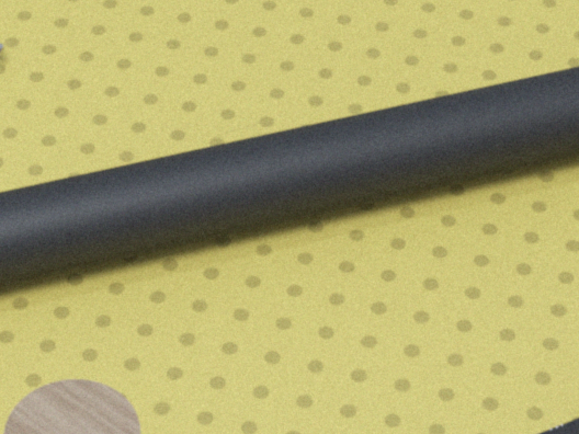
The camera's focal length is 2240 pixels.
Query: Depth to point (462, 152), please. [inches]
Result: About 23.9 inches.
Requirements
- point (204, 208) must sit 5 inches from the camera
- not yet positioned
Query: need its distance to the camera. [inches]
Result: About 23.4 inches.
